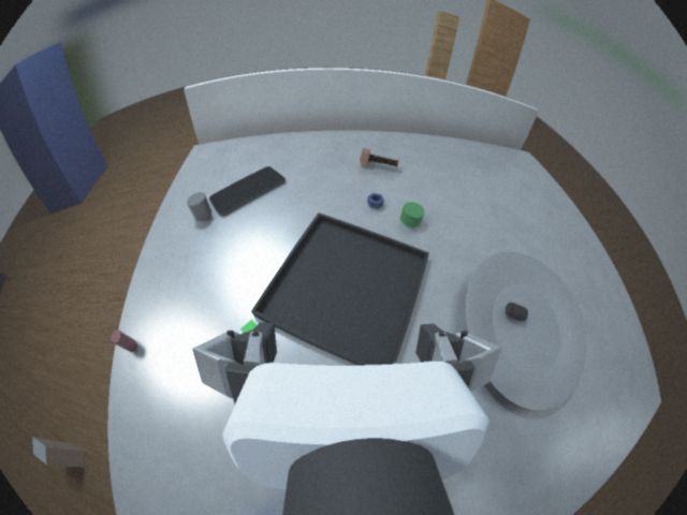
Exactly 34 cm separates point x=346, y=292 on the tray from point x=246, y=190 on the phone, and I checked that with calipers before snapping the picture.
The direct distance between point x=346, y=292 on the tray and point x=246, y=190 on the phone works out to 34 cm.
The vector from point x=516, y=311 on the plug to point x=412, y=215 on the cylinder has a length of 28 cm.
